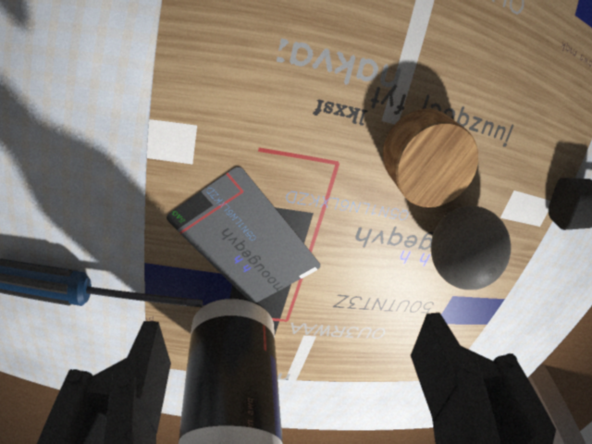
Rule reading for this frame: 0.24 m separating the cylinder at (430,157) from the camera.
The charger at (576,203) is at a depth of 0.275 m.
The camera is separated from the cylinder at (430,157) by 0.24 m.
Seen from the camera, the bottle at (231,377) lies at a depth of 0.26 m.
